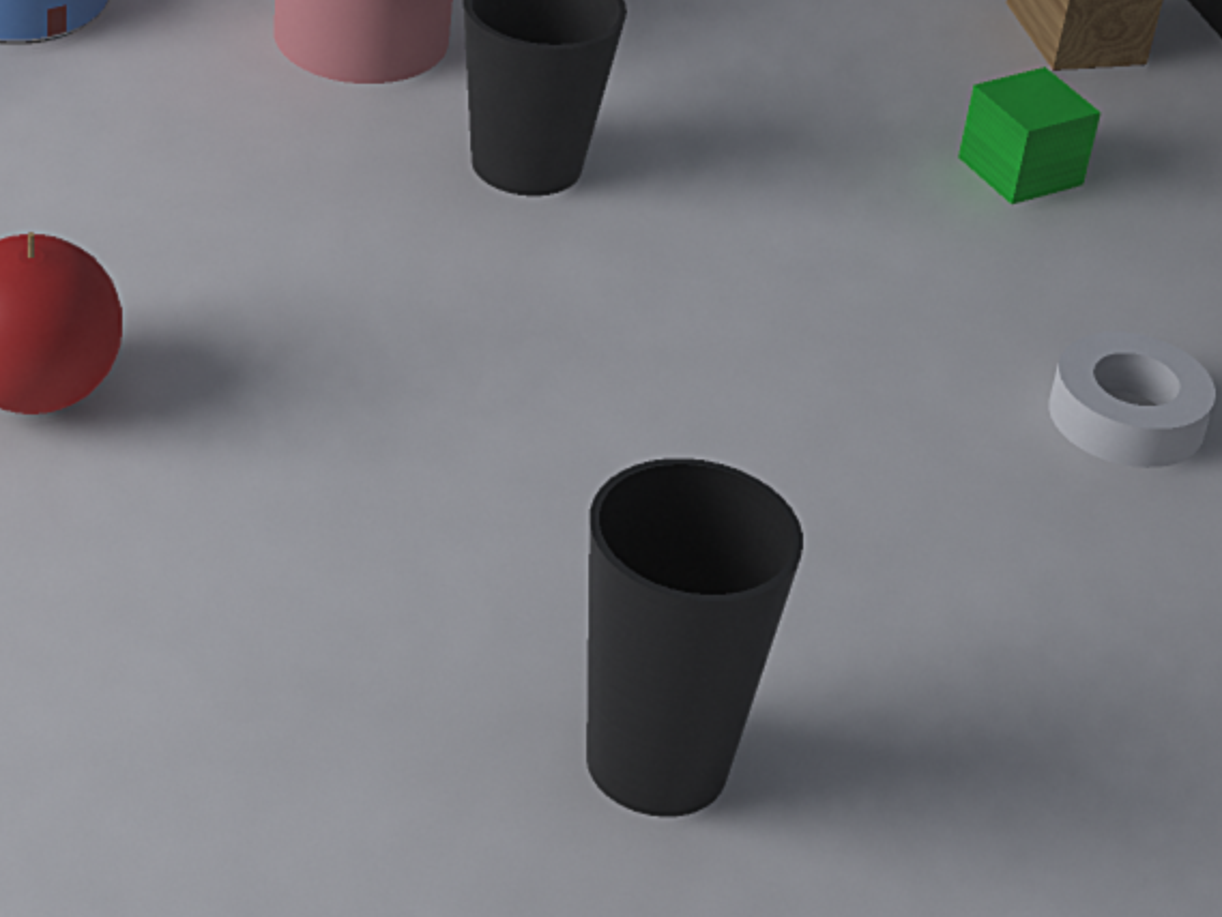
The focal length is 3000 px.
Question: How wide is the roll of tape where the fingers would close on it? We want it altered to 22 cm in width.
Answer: 5.6 cm

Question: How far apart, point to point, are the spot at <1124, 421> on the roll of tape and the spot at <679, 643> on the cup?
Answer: 28.3 cm

